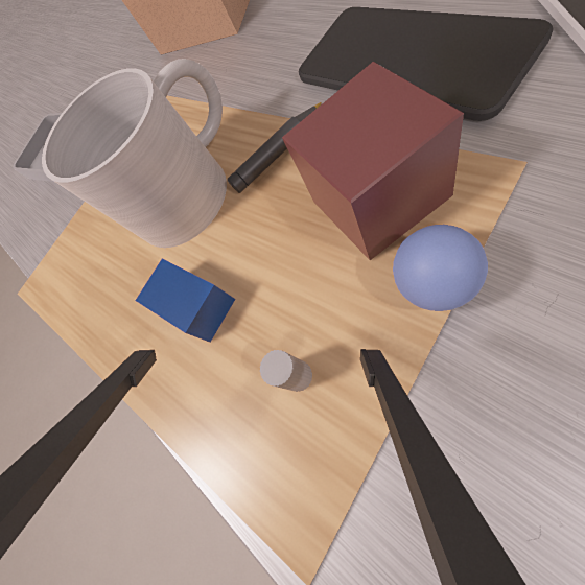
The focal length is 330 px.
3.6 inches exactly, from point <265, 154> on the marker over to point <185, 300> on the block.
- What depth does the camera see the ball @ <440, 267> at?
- 4.1 inches.
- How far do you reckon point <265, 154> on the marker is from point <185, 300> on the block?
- 3.6 inches.
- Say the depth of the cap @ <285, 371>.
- 4.6 inches.
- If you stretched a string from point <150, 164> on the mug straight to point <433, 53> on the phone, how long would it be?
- 6 inches.
